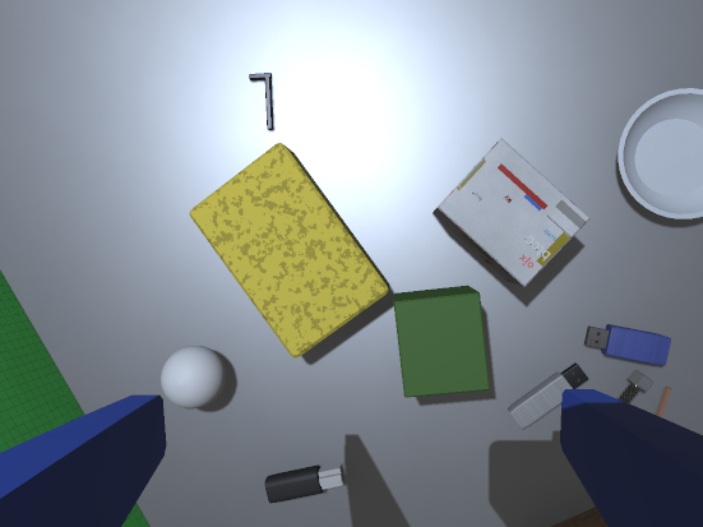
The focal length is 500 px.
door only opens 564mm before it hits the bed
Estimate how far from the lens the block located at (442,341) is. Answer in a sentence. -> The block located at (442,341) sits 274mm from the camera.
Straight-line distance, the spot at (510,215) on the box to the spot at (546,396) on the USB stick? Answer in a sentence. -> Taking depth into account, the spot at (510,215) on the box and the spot at (546,396) on the USB stick are 122mm apart.
